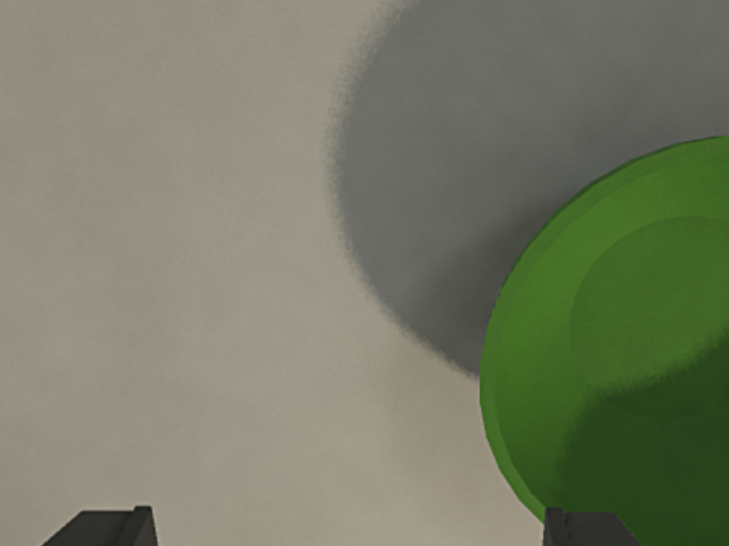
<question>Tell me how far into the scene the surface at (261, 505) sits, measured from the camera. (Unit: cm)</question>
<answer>about 21.4 cm</answer>
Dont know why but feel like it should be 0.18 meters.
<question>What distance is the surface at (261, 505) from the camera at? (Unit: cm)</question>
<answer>about 21.4 cm</answer>
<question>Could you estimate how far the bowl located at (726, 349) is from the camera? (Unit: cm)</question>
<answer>about 18.7 cm</answer>
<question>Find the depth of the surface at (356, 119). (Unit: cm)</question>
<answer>about 18 cm</answer>
